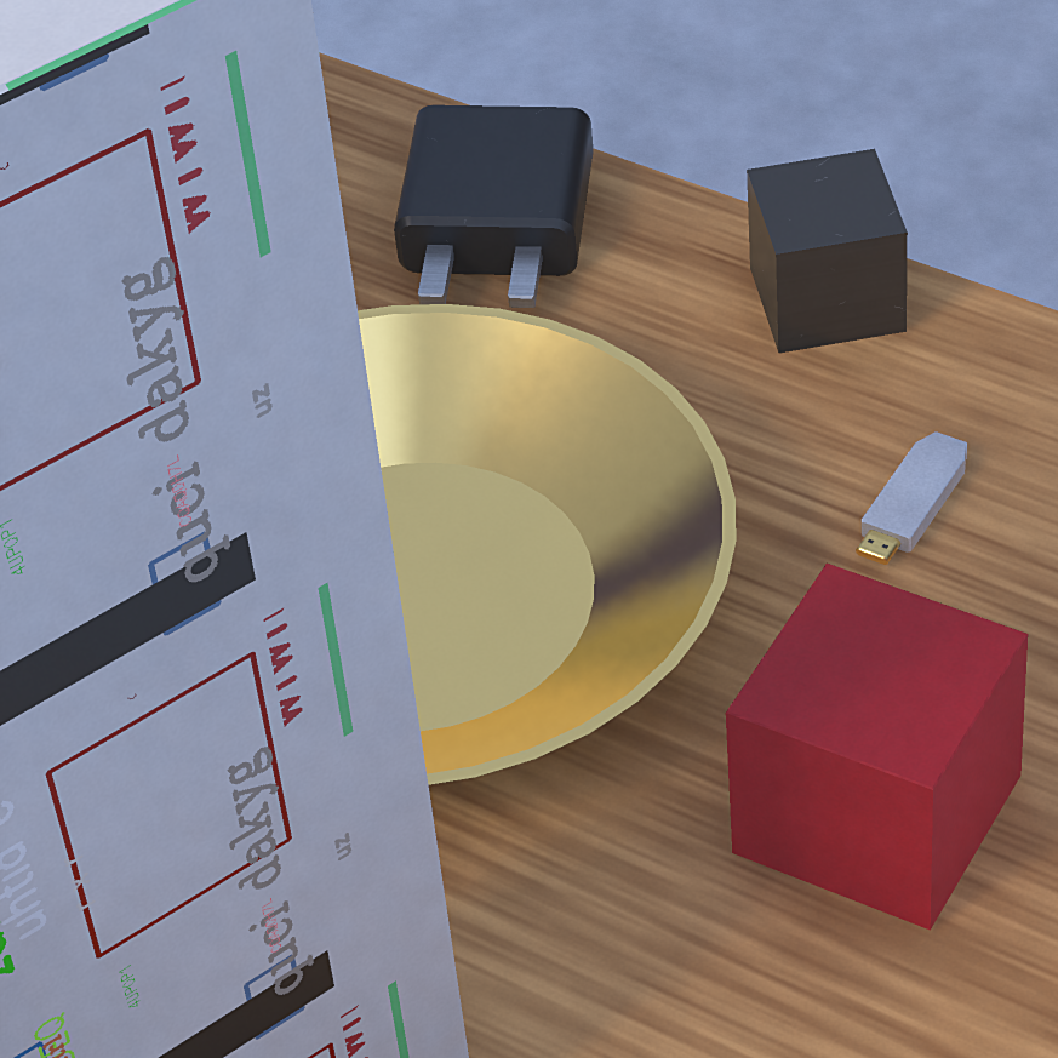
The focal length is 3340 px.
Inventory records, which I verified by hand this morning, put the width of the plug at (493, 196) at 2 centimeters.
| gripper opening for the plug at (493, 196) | 2 centimeters |
